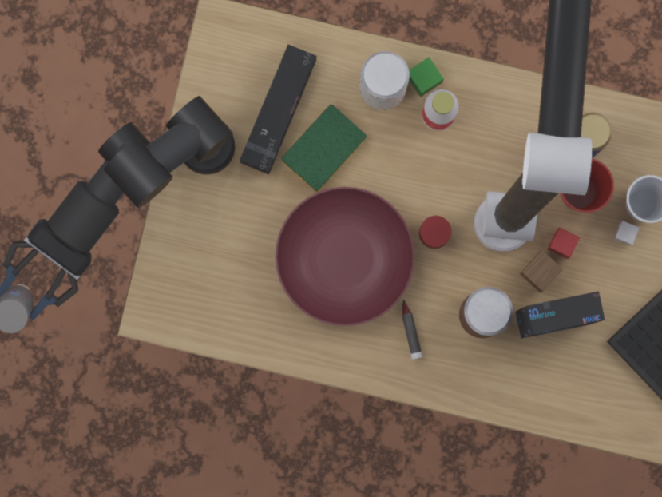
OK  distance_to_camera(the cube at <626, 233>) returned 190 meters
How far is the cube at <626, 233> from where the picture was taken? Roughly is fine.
It looks closer to 3 meters, so I'd double-check that 190 meters.
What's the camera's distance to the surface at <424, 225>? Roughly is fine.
about 3 meters
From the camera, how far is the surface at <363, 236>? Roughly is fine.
about 3.1 meters
